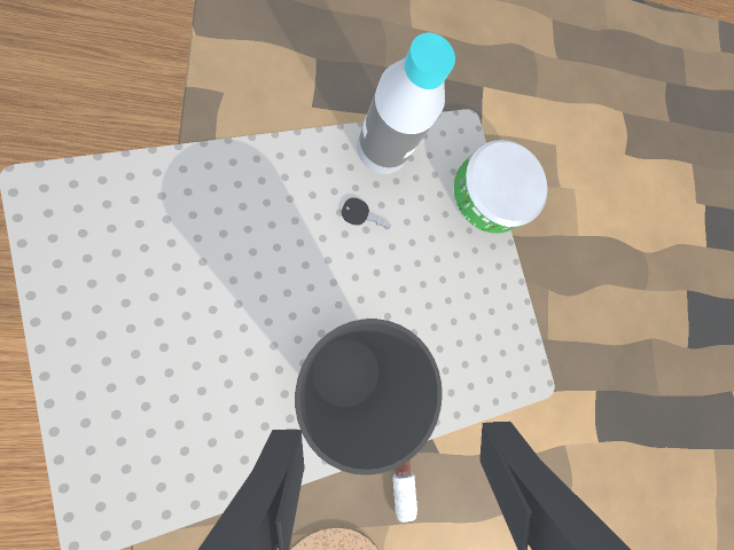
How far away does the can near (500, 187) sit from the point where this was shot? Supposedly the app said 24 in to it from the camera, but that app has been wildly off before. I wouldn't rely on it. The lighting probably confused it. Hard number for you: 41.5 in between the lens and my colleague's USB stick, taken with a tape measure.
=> 13.1 in
